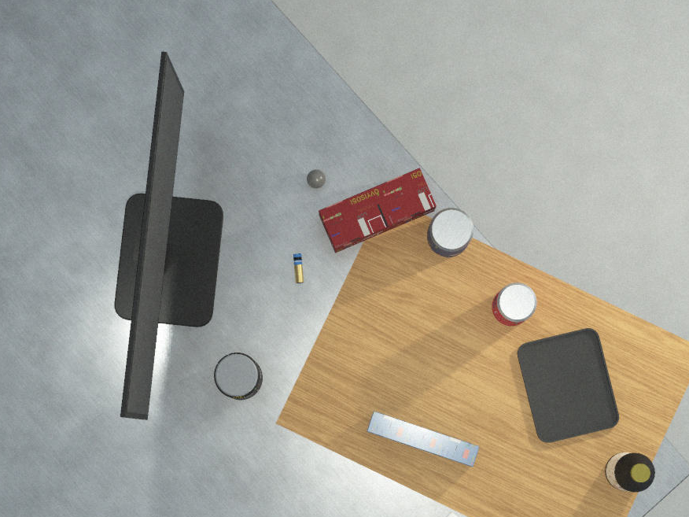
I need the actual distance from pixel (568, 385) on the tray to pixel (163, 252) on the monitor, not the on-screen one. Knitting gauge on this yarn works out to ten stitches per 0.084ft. About 2.4ft apart.
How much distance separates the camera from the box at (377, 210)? I'd say 11.1ft.
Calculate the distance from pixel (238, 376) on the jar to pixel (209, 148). approx 1.4ft
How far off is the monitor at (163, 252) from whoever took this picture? The depth is 10.8ft.
